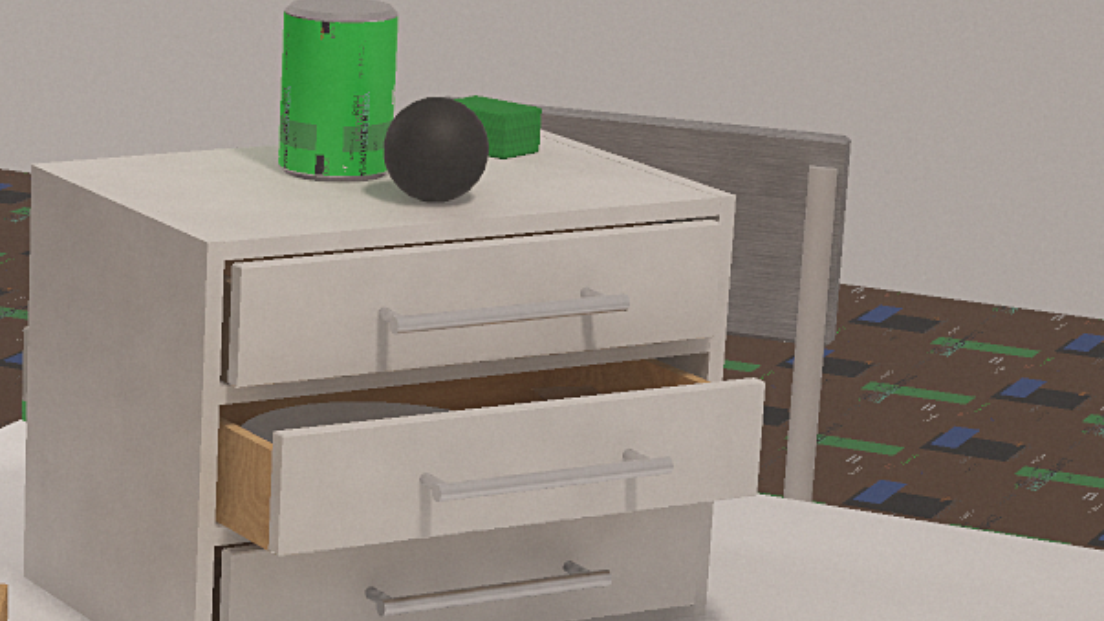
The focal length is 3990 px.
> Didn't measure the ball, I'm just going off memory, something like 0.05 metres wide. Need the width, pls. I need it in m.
Around 0.06 metres across.
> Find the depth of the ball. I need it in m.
Depth: 2.5 metres.
